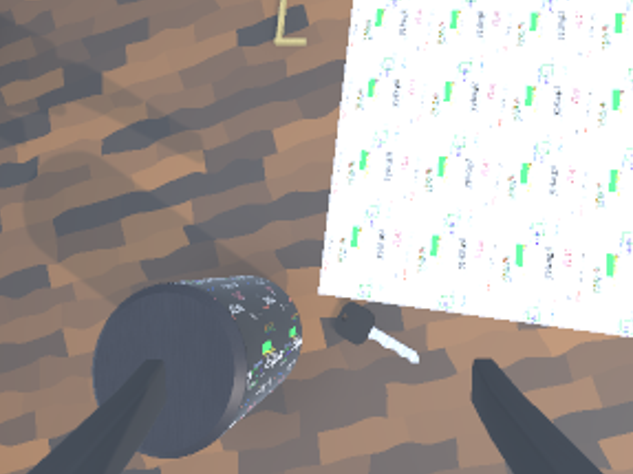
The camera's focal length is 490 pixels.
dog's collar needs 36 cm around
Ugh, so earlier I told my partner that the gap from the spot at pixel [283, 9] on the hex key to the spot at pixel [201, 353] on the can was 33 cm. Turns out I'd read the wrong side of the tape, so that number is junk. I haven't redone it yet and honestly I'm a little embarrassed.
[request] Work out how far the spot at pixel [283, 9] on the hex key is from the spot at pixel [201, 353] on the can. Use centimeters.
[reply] 24
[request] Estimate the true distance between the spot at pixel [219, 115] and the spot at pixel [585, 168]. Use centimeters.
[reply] 24
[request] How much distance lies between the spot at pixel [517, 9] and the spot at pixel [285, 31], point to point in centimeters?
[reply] 16
